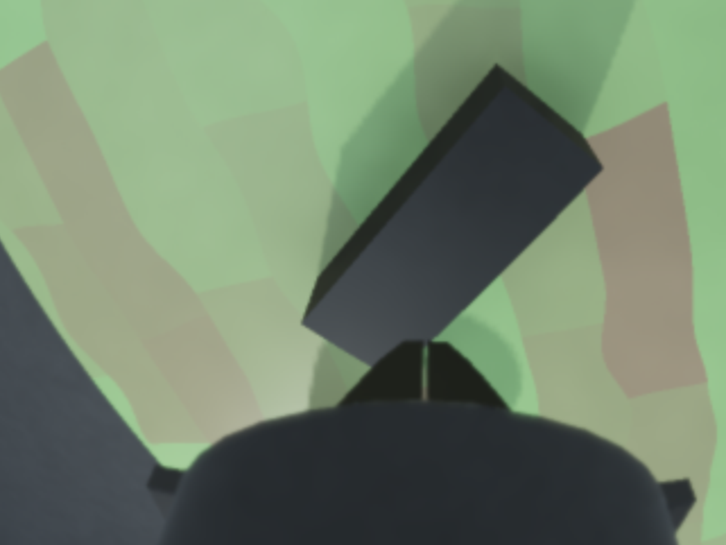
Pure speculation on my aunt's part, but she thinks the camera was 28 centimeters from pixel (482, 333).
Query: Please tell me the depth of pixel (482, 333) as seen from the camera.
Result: 25.6 centimeters
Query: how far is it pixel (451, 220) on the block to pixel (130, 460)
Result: 166 centimeters
